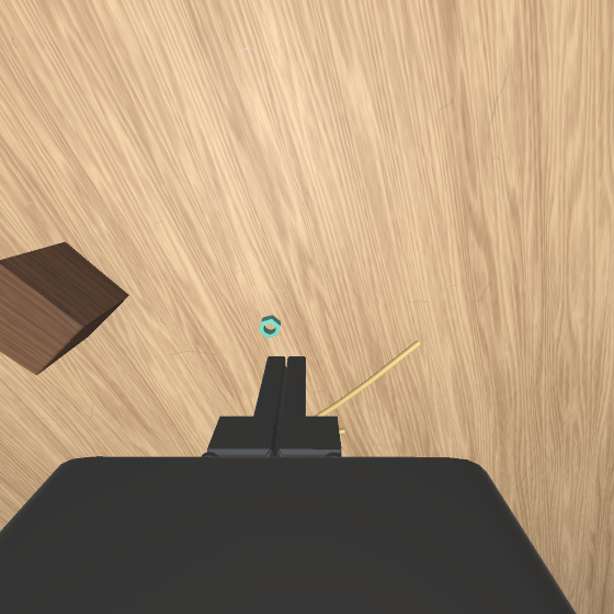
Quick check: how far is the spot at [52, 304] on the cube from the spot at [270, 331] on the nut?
approximately 11.7 cm
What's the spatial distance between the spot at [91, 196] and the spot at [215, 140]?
approximately 7.9 cm
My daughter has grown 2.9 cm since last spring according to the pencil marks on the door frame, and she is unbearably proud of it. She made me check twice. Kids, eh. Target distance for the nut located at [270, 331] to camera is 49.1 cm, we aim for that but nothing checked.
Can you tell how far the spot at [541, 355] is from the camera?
approximately 21.7 cm
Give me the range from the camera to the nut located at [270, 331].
approximately 20.3 cm
